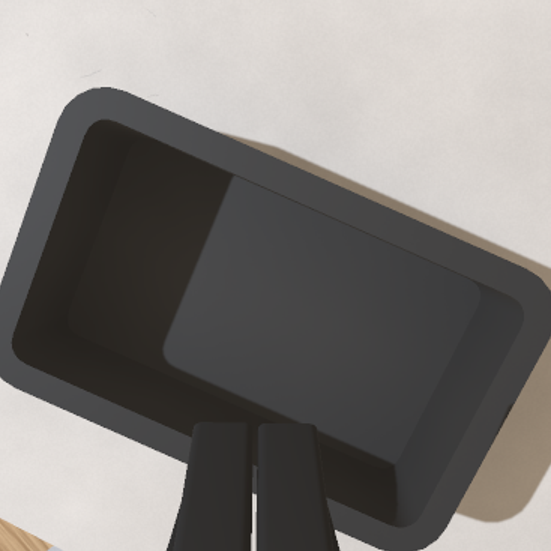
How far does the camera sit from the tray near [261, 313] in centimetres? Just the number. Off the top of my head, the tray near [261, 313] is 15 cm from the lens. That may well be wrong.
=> 18.8
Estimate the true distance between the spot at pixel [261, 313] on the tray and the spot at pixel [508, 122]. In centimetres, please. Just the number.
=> 9.3
